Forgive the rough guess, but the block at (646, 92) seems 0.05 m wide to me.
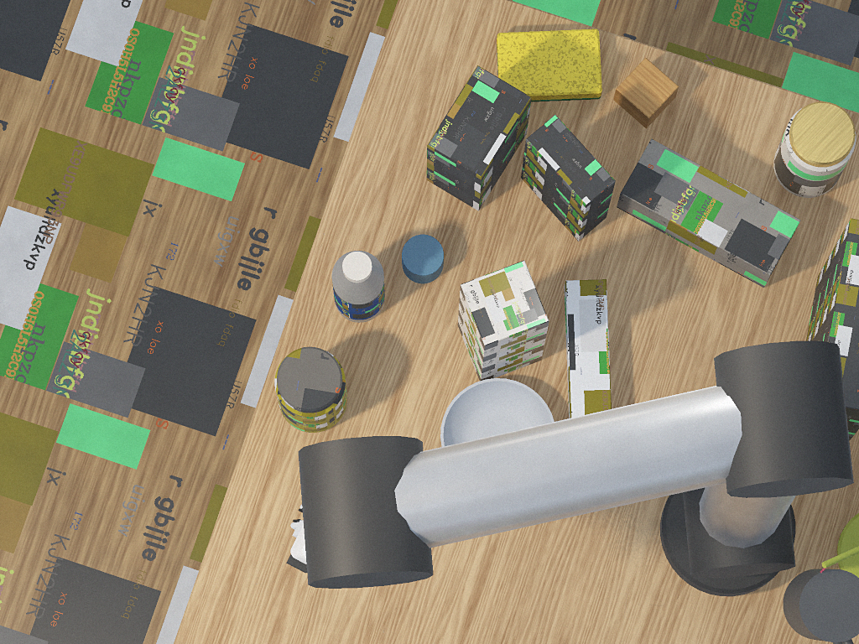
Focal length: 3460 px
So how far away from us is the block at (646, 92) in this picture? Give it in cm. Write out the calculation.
Physical size ≈ 5.2 cm
Edge pixels: (627, 77), (664, 109)
Size in pixels = sqrt((664 - 627)^2 + (109 - 77)^2) = 49 px
Depth = focal length * physical size / size in pixels = 3460 * 5.2 / 49 = 367.2 cm
